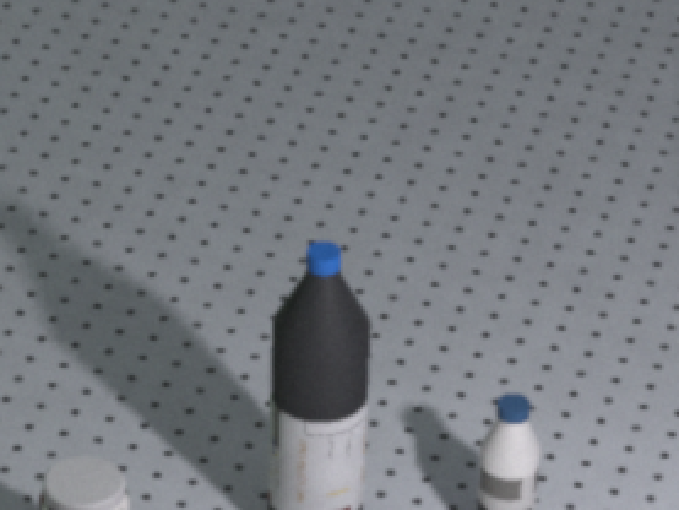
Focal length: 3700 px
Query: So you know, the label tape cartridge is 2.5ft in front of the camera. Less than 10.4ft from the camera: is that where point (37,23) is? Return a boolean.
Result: False
